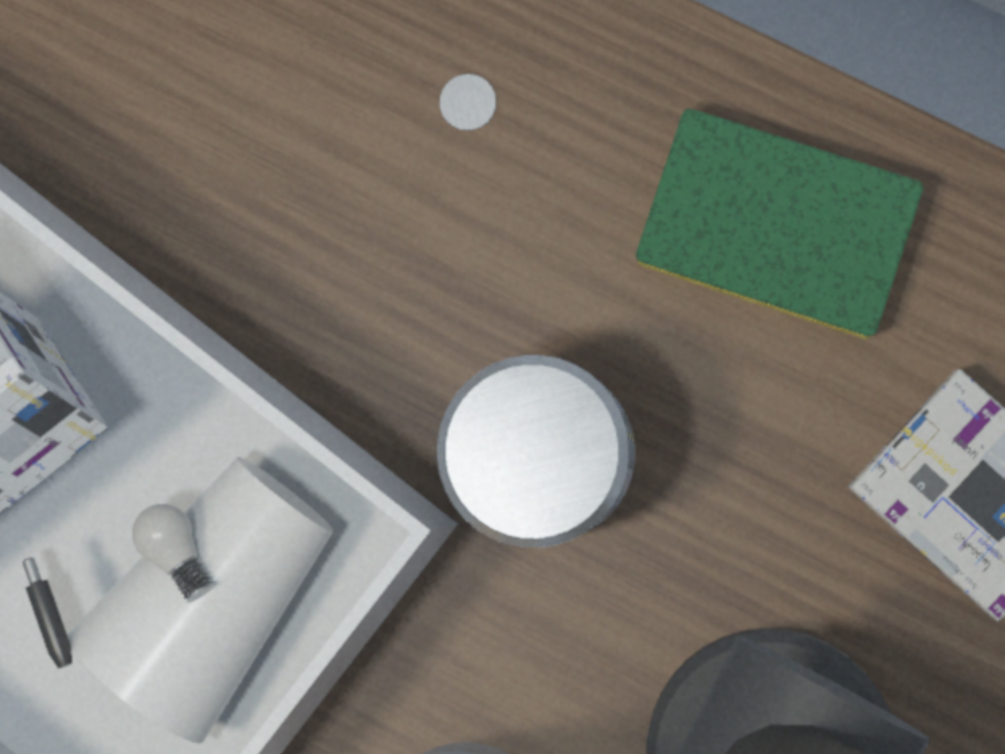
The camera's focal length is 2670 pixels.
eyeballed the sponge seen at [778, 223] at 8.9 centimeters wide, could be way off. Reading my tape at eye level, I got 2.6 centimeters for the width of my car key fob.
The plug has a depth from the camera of 108.8 centimeters.
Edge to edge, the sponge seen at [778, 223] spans 6.8 centimeters.
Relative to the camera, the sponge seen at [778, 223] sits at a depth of 110.6 centimeters.
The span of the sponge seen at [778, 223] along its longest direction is 10.4 centimeters.
